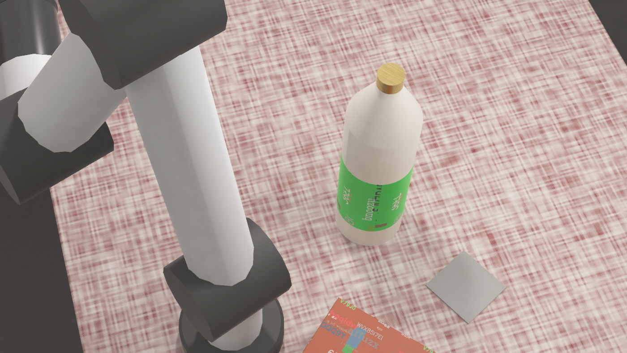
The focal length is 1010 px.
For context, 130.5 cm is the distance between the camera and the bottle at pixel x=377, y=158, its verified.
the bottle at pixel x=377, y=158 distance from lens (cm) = 130.5
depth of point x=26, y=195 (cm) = 110.1
